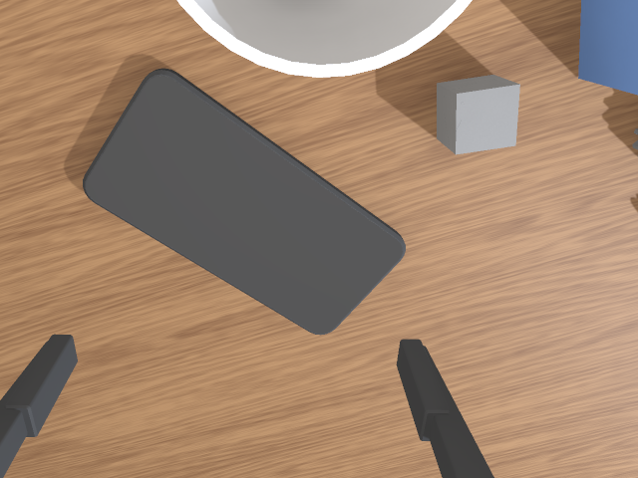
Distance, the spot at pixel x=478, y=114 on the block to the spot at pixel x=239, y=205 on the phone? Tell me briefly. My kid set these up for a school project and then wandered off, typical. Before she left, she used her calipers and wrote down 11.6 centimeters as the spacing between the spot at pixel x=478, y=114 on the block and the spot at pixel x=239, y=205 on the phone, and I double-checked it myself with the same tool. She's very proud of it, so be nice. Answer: From what you told me, 11.6 centimeters.
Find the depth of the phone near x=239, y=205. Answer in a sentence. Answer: That's 24.7 centimeters.
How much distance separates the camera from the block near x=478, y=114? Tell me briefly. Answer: Depth: 22.2 centimeters.
